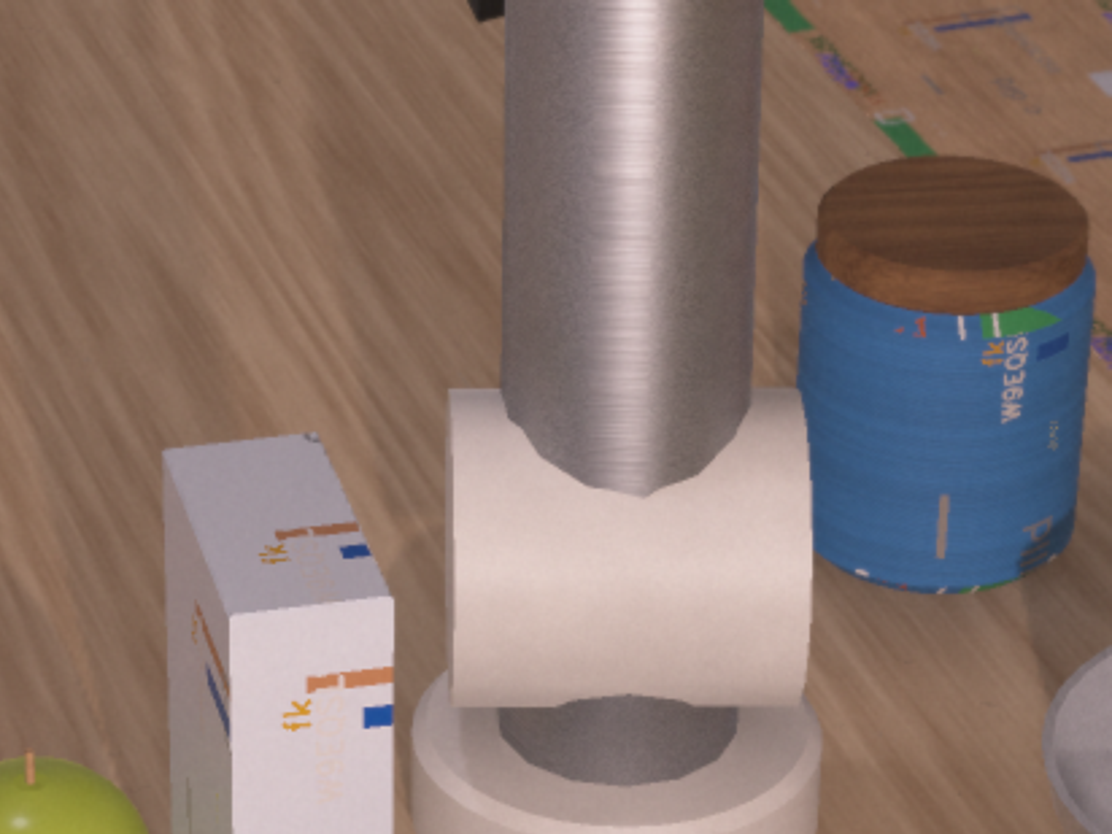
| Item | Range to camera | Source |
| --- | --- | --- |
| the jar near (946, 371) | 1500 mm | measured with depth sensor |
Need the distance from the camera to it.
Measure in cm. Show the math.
Distance from the camera ≈ 150.0 cm (from the question)
No estimate is needed, so the answer is 150.0 cm.
